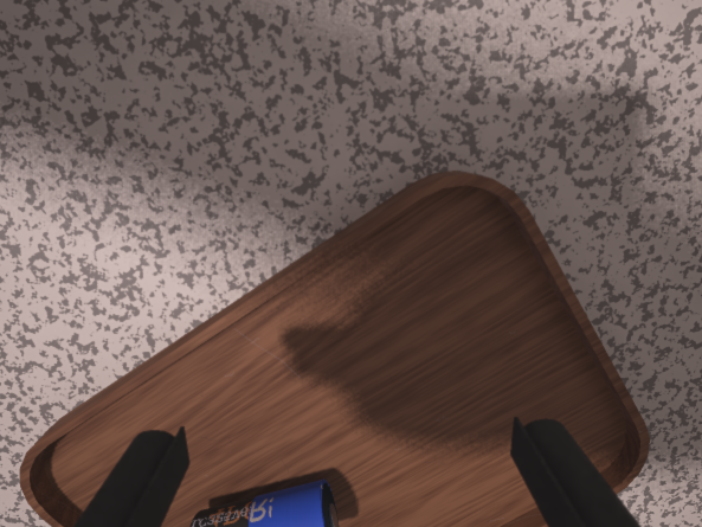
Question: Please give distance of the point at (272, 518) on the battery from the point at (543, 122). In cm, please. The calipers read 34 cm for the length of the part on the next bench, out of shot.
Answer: ~16.1 centimeters

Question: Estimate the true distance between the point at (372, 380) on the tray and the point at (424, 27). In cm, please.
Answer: ~11.7 centimeters

